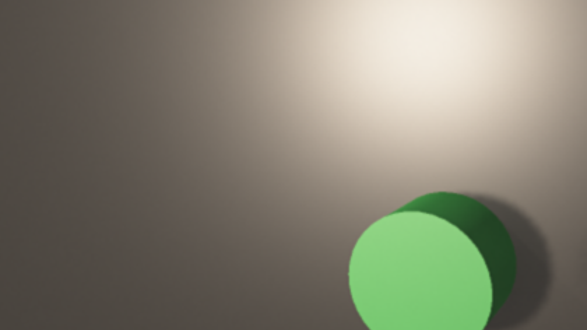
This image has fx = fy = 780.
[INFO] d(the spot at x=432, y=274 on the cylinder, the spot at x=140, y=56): 14 centimetres
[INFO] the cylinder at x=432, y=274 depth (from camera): 23 centimetres
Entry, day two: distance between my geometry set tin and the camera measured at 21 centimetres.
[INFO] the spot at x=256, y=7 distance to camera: 27 centimetres
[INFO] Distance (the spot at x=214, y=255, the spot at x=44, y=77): 10 centimetres
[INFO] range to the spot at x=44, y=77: 33 centimetres
